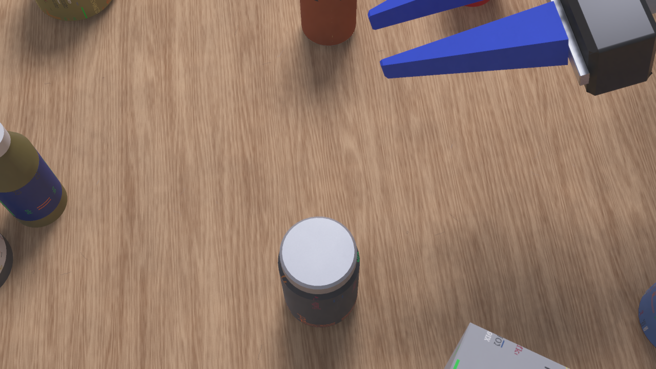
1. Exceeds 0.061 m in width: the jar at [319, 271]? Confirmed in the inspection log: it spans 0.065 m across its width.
Yes.
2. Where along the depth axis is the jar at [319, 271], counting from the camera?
0.619 m.
